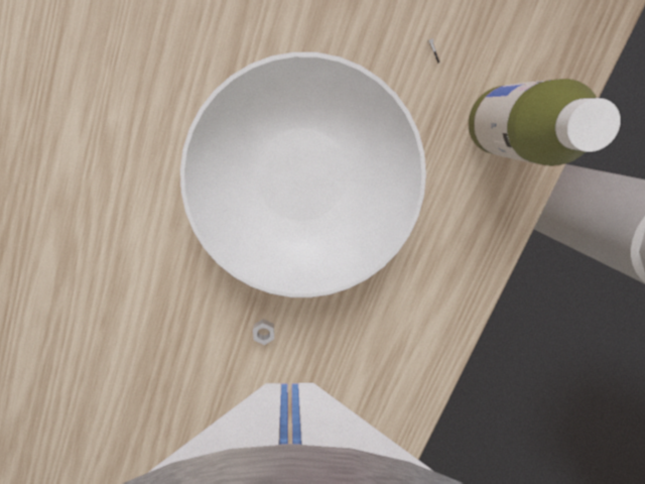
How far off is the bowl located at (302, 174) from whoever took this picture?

40.8 cm

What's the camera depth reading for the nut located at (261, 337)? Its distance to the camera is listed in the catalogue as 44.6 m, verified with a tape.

That 44.6 m doesn't fit this picture. I'd estimate 44.6 cm.

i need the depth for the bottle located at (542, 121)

31.1 cm

